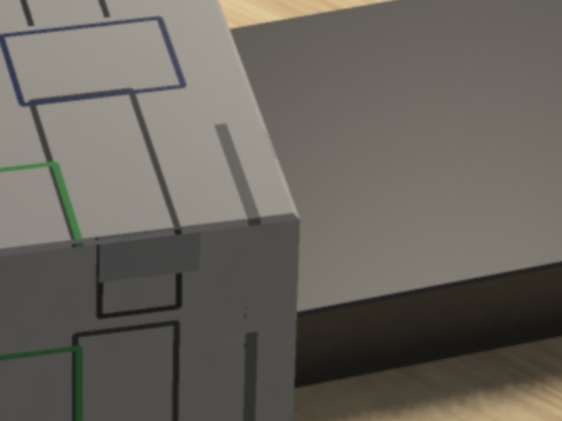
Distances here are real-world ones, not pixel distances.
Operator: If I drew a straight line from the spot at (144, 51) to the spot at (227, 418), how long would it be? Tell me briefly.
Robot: About 0.06 m.
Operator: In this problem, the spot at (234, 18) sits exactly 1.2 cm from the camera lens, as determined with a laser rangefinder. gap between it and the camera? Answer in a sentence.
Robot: About 1.17 m, going by the photo. Is 1.2 cm a typo?
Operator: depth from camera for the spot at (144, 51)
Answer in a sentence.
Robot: I'd say 0.79 m.
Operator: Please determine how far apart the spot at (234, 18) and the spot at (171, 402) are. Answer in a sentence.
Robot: They're about 0.41 m apart.
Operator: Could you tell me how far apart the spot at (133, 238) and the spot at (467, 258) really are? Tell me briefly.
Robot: roughly 0.33 m
